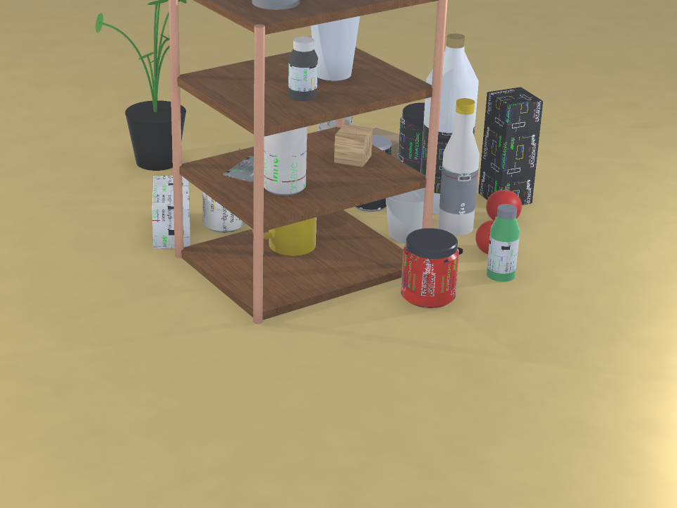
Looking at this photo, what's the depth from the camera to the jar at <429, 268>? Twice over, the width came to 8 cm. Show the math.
Physical size ~ 8.0 cm (as stated)
Opposite edges: (402, 265), (457, 270)
Size in the image = sqrt((457 - 402)**2 + (270 - 265)**2) = 55 px
Focal length ~ 1390 px
Distance from the camera = focal length * physical size / size in the image = 1390 * 8.0 / 55 = 202.2 cm
